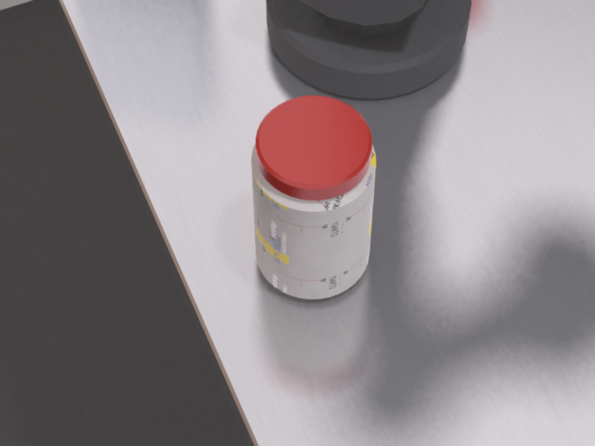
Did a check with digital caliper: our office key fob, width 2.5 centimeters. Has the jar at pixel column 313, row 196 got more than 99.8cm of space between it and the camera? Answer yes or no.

No

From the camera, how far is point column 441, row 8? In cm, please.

100.5

